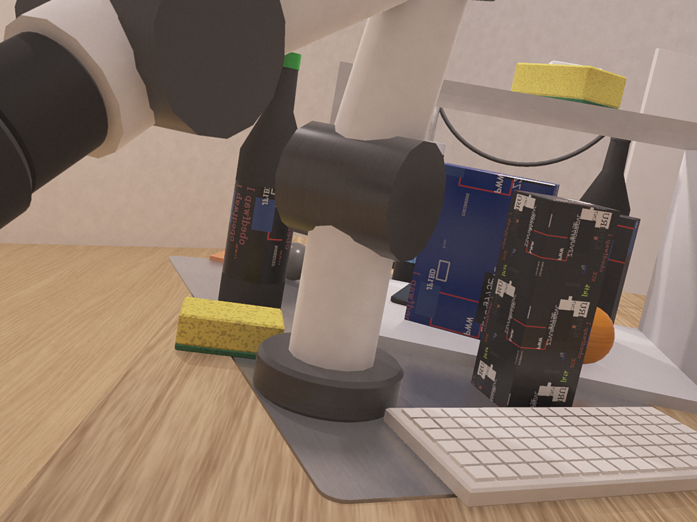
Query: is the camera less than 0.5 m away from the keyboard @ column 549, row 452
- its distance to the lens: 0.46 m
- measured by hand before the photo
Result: Yes.
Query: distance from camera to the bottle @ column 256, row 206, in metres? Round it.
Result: The camera is 0.67 m from the bottle @ column 256, row 206.
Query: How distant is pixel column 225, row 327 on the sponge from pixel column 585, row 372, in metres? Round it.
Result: It comes to 0.34 m.
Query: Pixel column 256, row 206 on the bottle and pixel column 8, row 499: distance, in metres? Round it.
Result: It comes to 0.89 m.
